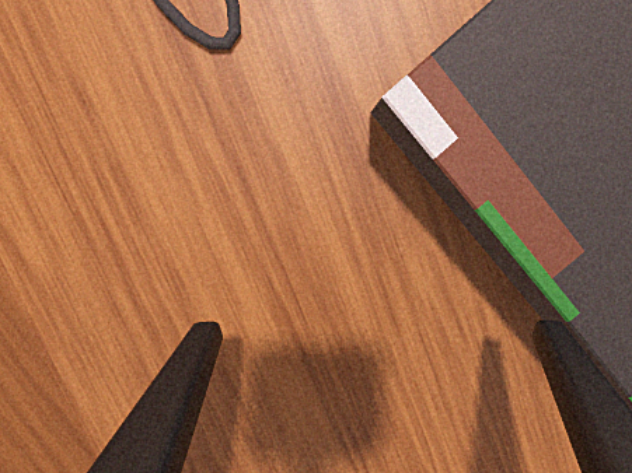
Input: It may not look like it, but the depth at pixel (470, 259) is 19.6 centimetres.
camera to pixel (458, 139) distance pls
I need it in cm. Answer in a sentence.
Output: The depth is 14 centimetres.
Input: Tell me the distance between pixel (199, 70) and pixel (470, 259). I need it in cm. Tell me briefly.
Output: Straight line: 14.6 centimetres.
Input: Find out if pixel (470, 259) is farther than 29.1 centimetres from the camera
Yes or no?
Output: no
